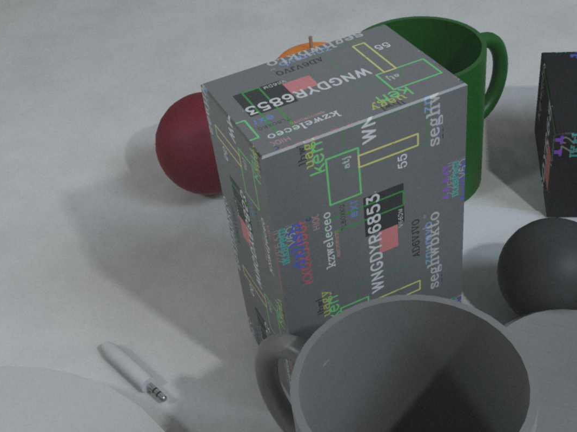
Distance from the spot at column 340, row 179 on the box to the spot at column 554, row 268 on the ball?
A straight line from the spot at column 554, row 268 on the ball to the spot at column 340, row 179 on the box would be 13.3cm long.
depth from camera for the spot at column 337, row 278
The distance from the camera to the spot at column 337, row 278 is 36.5cm.
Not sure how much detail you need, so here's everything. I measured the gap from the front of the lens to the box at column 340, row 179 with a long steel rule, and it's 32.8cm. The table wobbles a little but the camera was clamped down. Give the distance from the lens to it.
In camera coordinates, the box at column 340, row 179 has a depth of 32.8cm.
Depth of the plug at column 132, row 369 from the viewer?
Along the camera's viewing axis, the plug at column 132, row 369 is 43cm out.
